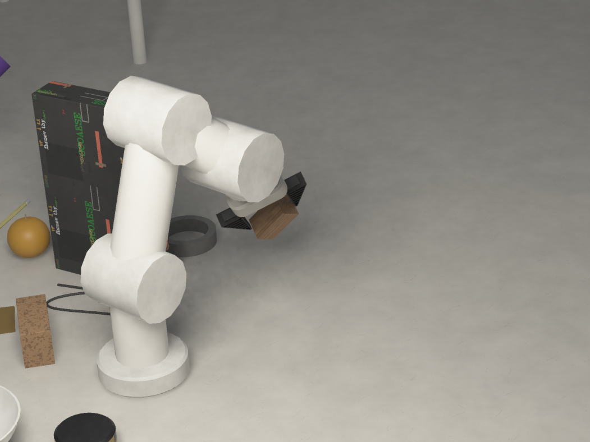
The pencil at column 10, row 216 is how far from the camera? 2.83m
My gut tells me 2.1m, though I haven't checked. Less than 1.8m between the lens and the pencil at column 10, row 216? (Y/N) N
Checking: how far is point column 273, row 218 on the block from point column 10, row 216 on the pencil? 0.56m
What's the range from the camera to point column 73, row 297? 2.59m
